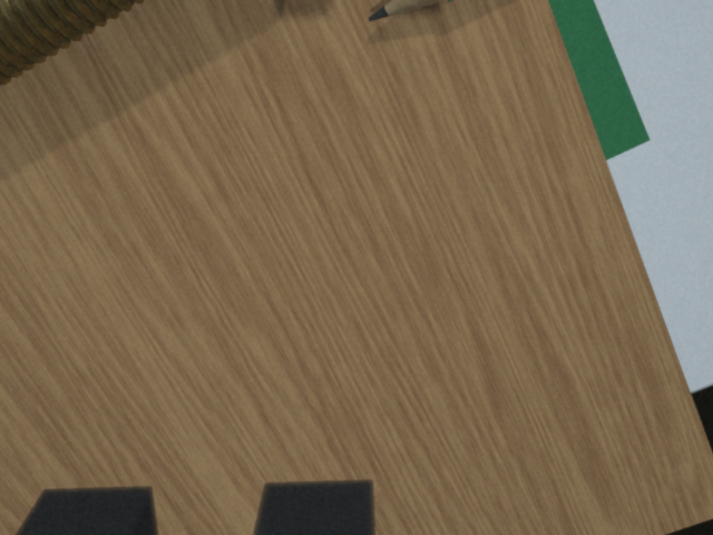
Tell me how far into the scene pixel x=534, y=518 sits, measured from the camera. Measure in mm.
284 mm
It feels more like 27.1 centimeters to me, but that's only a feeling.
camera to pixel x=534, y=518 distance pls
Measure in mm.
284 mm
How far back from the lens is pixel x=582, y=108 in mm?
233 mm
